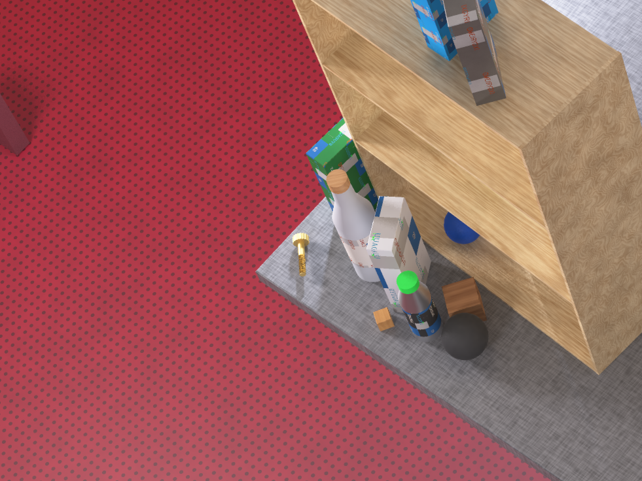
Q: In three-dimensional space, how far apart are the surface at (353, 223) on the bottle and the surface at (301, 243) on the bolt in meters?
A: 0.19m
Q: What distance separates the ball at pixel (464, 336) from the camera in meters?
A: 3.89m
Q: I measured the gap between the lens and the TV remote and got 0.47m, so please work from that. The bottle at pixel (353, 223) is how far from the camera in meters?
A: 3.93m
